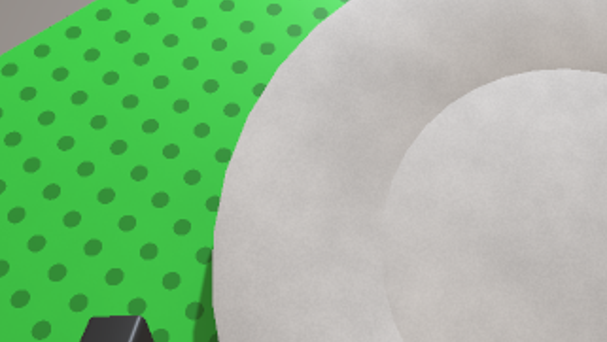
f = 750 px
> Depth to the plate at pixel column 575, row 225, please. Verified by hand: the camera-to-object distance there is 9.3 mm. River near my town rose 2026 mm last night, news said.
I think there's been a mix-up: it looks like 228 mm, not 9.3 mm.
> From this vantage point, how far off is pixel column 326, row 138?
237 mm.
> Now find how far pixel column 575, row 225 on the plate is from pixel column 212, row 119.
123 mm.
